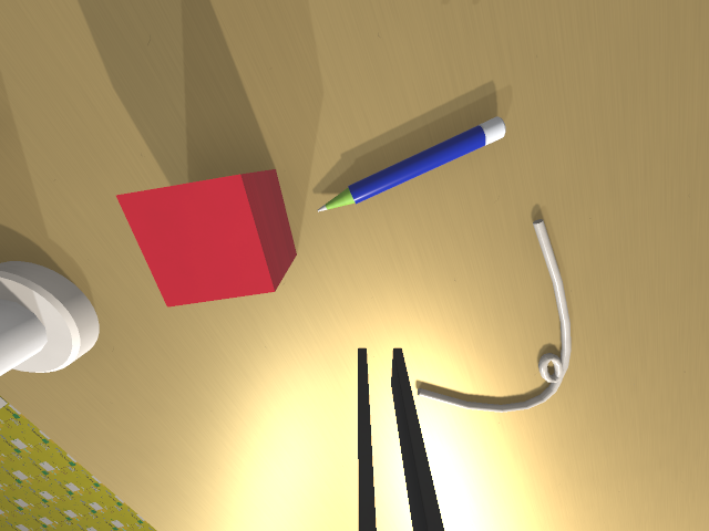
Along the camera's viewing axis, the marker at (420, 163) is 169 millimetres out.
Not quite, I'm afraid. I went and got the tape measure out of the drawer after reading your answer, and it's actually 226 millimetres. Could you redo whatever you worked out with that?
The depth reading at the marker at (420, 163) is 226 millimetres.
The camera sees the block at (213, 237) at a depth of 183 millimetres.
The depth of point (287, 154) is 239 millimetres.
